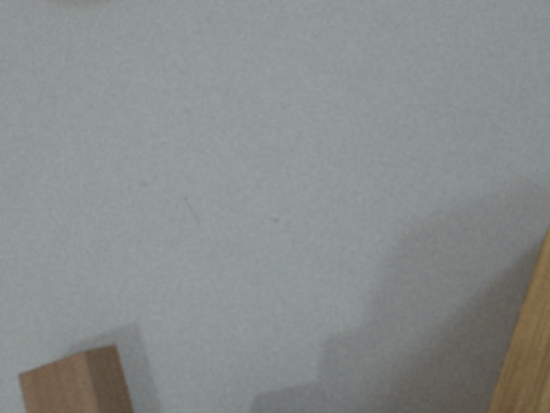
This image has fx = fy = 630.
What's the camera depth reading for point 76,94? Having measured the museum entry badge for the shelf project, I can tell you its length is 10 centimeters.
~18.8 centimeters
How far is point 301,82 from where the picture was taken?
~16.1 centimeters
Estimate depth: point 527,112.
~14.2 centimeters
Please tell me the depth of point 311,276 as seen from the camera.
~15.6 centimeters
